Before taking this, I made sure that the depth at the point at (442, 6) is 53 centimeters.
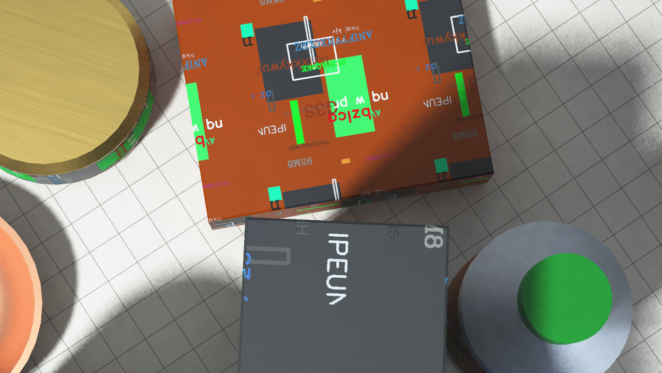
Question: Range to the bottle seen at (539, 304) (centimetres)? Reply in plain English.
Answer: That's 42.3 cm.

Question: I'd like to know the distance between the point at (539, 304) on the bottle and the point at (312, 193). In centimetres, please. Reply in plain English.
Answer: It comes to 12 cm.

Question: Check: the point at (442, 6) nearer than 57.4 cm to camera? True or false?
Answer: True

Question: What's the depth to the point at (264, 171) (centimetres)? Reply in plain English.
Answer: Depth: 52.1 cm.

